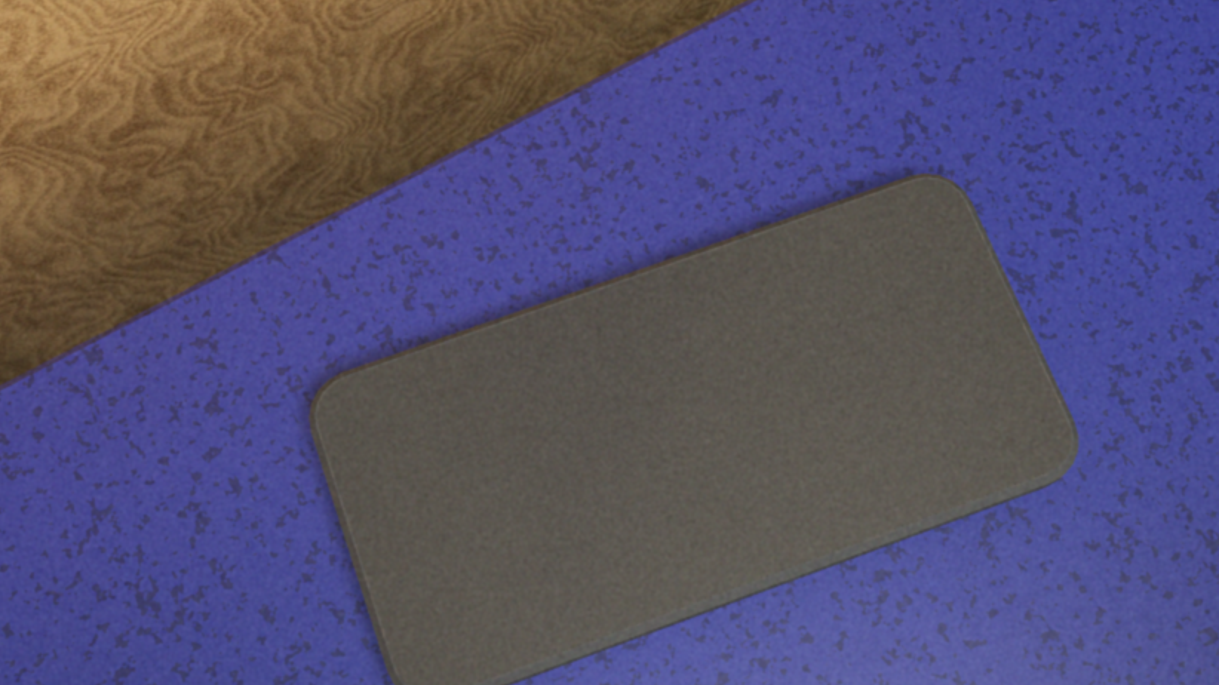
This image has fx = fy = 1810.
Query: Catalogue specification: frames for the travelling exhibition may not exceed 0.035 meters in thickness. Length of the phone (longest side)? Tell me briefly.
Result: About 0.152 meters.
